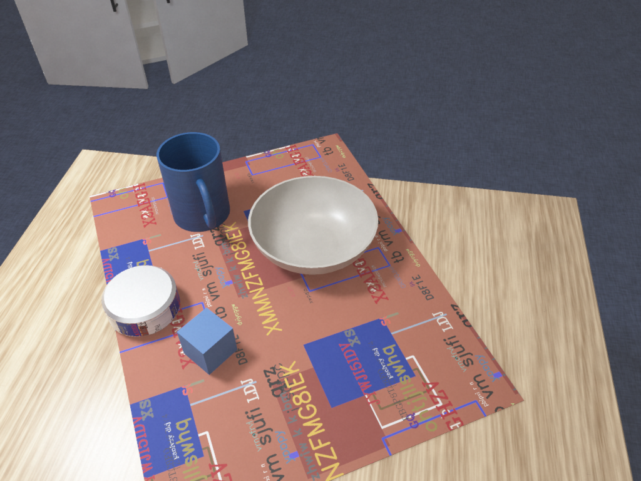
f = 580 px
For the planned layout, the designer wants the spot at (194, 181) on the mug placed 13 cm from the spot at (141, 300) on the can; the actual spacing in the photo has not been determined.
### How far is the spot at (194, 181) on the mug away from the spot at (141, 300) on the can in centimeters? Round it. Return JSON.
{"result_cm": 16}

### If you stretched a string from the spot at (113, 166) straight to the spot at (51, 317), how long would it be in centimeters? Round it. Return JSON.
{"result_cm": 28}

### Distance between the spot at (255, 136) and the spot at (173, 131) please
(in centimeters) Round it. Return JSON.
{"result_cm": 29}

